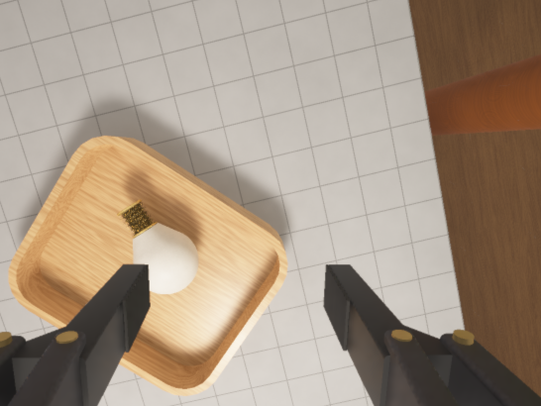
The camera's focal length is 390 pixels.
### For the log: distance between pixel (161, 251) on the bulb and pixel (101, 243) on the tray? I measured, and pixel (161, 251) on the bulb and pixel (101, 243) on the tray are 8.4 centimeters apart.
From what you told me, 8.4 centimeters.

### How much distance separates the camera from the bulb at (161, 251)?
It's 30.9 centimeters away.

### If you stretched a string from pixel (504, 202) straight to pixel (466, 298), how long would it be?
29.9 centimeters

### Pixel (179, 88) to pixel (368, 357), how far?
I get 30 centimeters.

